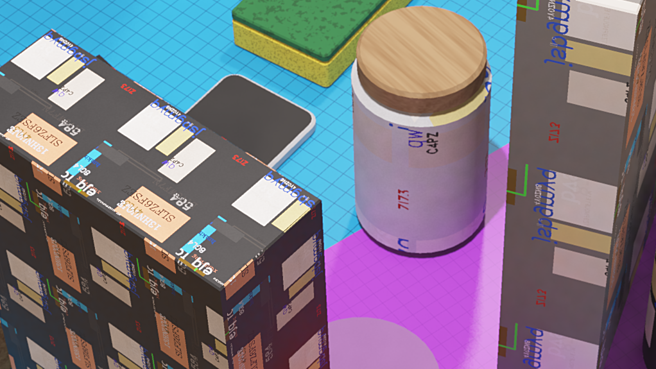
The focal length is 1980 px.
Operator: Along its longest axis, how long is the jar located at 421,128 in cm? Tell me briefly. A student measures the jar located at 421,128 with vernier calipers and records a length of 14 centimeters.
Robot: The longest visible dimension of the jar located at 421,128 is 14 centimeters.
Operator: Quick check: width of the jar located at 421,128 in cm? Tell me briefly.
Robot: The span of the jar located at 421,128 from edge to edge is 7.2 centimeters.
